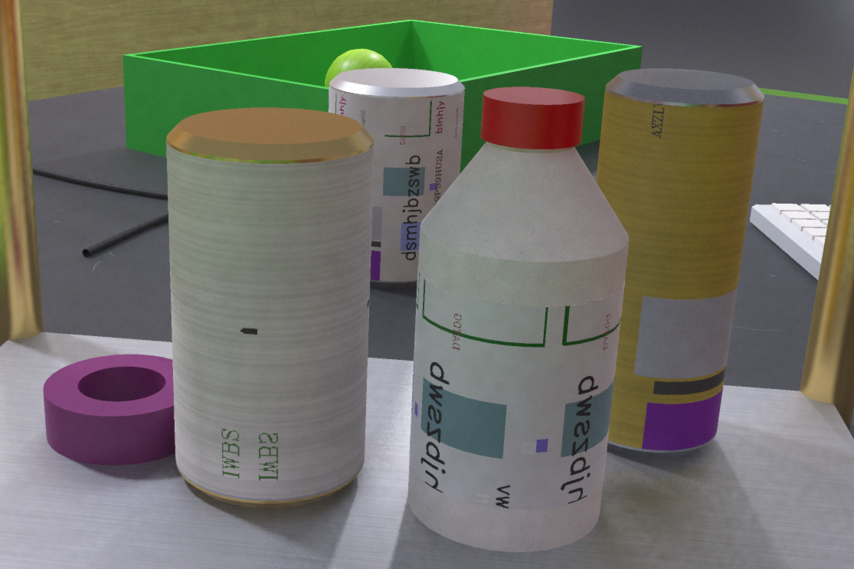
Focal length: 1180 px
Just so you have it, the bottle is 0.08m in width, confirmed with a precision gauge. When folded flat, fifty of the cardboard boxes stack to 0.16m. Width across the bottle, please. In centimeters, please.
8cm

